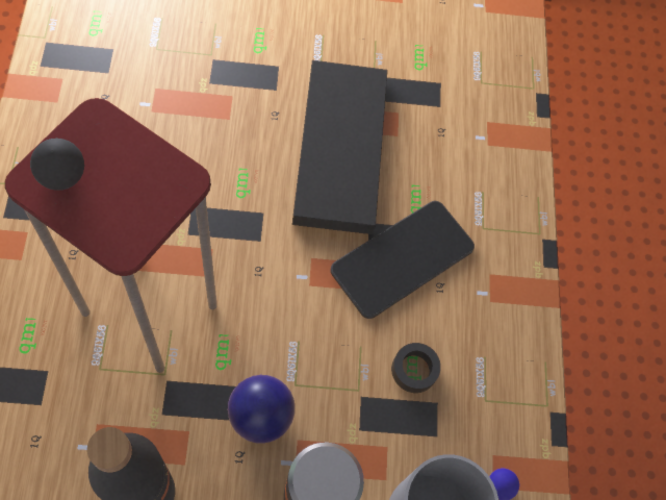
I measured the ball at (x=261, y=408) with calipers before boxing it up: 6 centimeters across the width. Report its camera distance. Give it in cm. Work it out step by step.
True span ~ 6.0 cm (given)
Edge pixels: (228, 409), (295, 409)
Apparent span = 295 - 228 = 67 px
Focal length ~ 850 px
Distance = focal length * true span / apparent span = 850 * 6.0 / 67 = 76.1 cm
